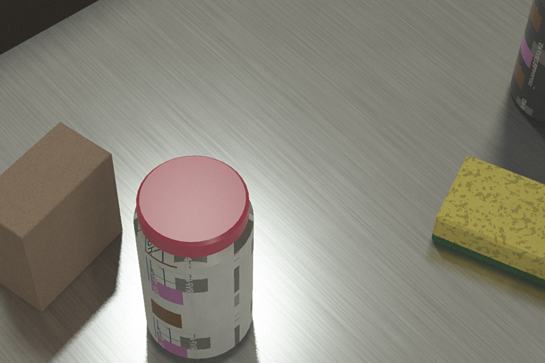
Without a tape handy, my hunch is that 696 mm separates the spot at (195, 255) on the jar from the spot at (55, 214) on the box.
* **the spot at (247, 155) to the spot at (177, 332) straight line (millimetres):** 180
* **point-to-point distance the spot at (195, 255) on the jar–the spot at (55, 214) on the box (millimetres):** 115
